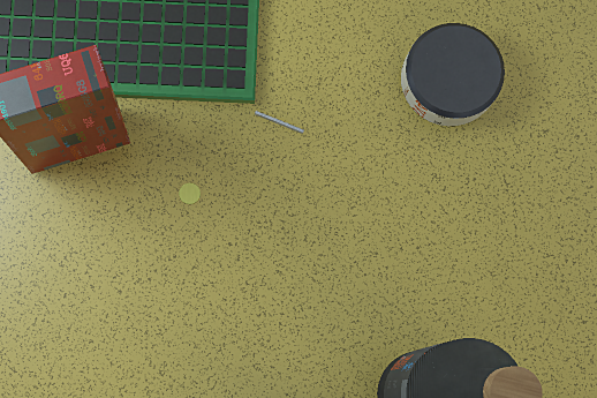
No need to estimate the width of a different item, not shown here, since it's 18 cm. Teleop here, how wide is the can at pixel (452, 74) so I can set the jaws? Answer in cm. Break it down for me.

Distance from the camera ≈ 92.5 cm
Endpoints: (415, 111), (488, 37)
Size in pixels = √((488 − 415)² + (111 − 37)²) = 104 px
Focal length ≈ 1070 px
True size = distance from the camera × size in pixels ÷ focal length = 92.5 × 104 ÷ 1070 = 9.0 cm
